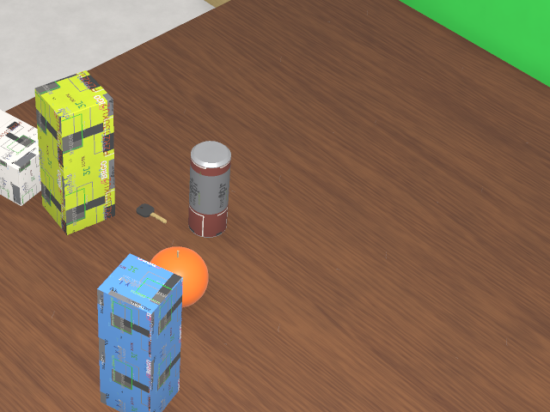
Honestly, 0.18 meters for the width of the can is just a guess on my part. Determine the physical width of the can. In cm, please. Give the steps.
Depth ≈ 175.5 cm
Opposite edges: (189, 188), (229, 190)
Apparent span = √((229 − 189)² + (190 − 188)²) = 40 px
Focal length ≈ 1330 px
True span = depth × apparent span / focal length = 175.5 × 40 / 1330 = 5.3 cm
